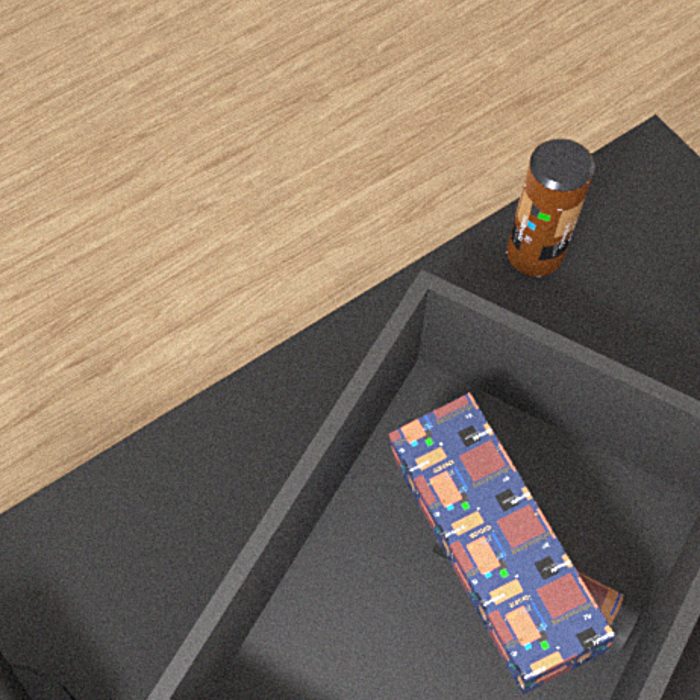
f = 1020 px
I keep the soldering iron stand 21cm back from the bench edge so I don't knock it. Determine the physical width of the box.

7.3cm.

